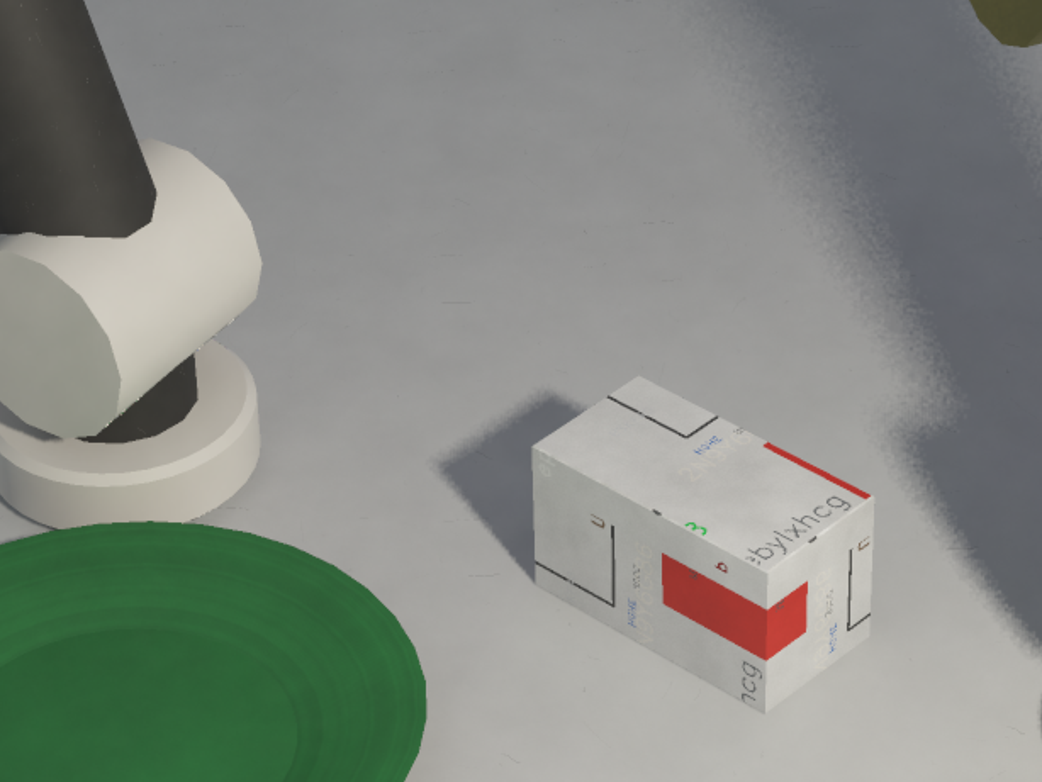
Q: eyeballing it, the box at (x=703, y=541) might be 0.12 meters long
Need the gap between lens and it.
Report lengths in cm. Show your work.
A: Real span ≈ 15.6 cm
Edges: (534, 457), (867, 629)
Span in the image = √((867 - 534)² + (629 - 457)²) = 375 px
Focal length ≈ 4100 px
Distance from the camera = focal length × real span / span in the image = 4100 × 15.6 / 375 = 170.6 cm
